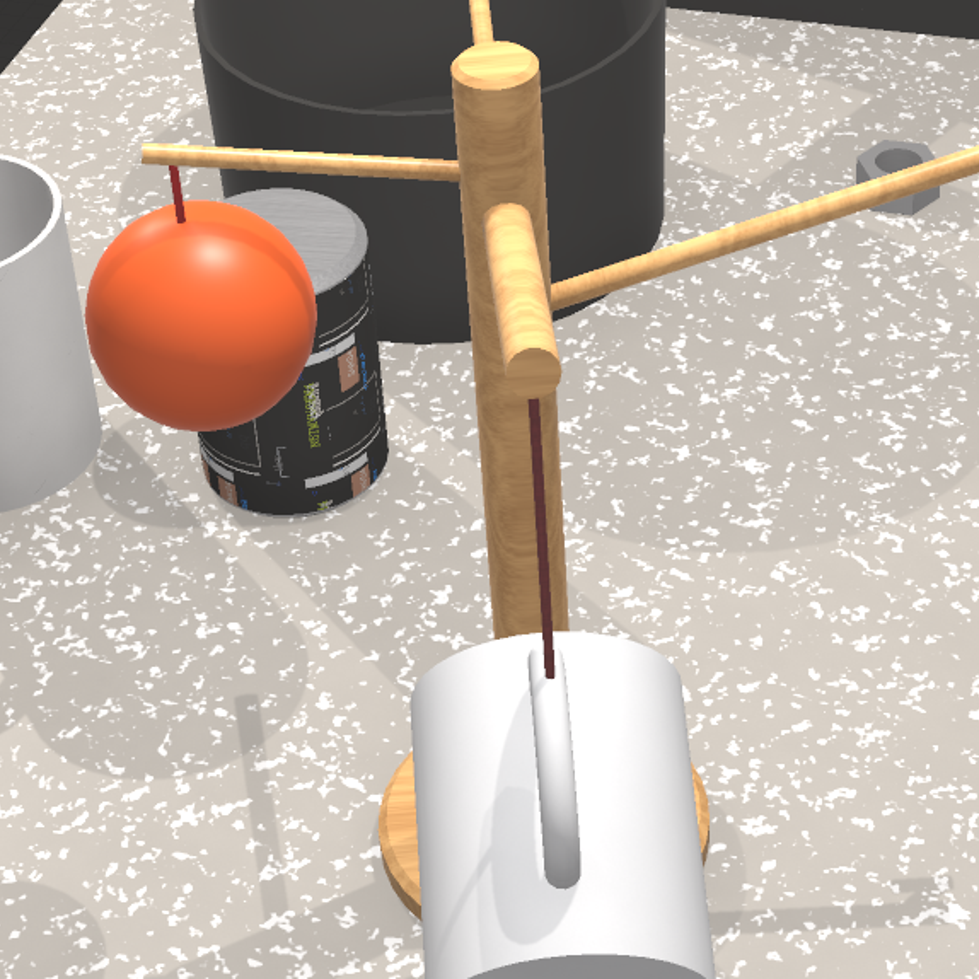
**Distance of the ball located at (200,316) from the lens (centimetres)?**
77.5 centimeters

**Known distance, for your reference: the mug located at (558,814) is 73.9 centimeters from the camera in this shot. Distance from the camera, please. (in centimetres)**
73.9 centimeters

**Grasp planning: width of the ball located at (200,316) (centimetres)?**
6.5 centimeters

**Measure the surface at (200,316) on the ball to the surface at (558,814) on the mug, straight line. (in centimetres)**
16.8 centimeters

